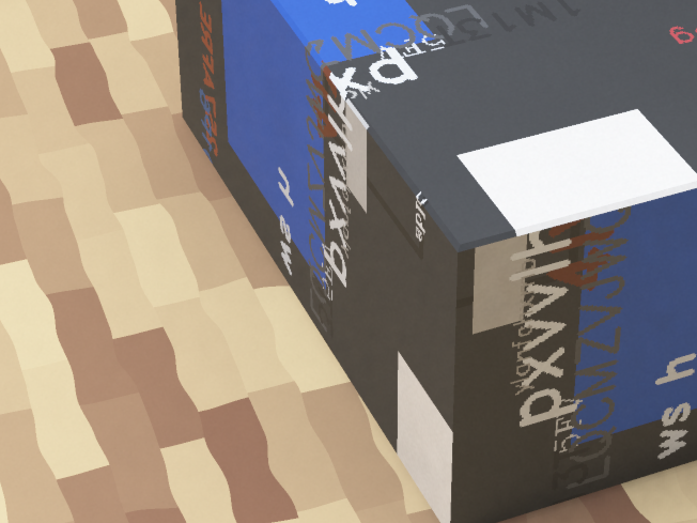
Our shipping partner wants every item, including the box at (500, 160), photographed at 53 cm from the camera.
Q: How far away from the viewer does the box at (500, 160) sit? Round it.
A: 39 cm
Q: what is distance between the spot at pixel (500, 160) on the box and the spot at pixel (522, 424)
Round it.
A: 5 cm
